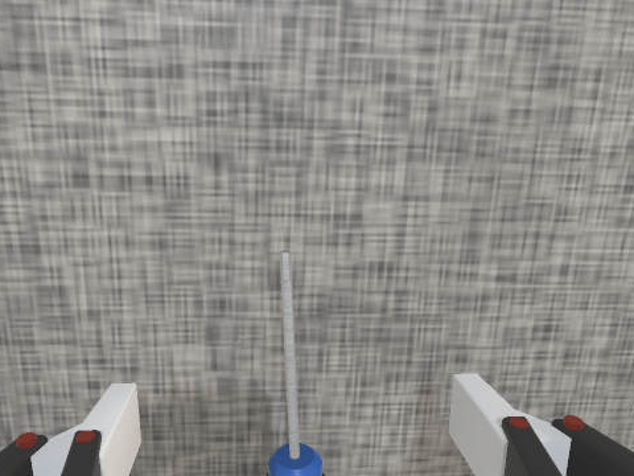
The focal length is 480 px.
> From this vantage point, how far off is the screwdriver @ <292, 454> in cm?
18.3 cm.
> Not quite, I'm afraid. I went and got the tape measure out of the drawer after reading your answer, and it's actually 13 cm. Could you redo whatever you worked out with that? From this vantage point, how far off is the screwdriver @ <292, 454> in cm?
13 cm.
